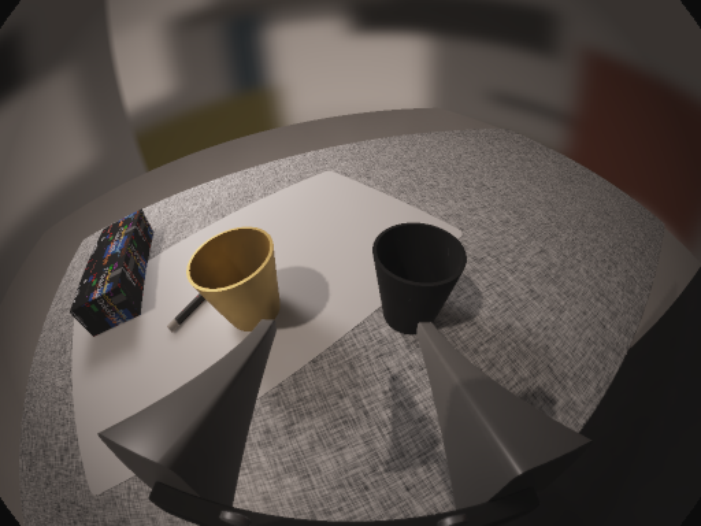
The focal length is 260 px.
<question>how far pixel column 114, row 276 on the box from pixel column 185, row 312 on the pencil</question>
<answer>Roughly 12 centimeters in a straight line.</answer>
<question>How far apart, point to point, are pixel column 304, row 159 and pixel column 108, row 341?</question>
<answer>Roughly 52 centimeters in a straight line.</answer>
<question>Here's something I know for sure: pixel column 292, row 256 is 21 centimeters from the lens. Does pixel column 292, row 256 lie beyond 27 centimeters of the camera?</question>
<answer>No.</answer>
